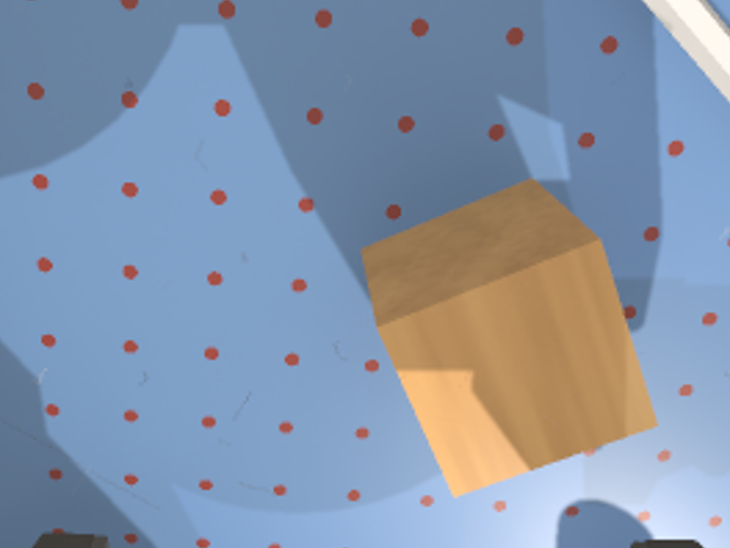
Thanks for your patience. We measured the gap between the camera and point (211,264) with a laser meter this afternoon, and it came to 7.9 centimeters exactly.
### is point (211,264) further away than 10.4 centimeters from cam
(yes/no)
No.

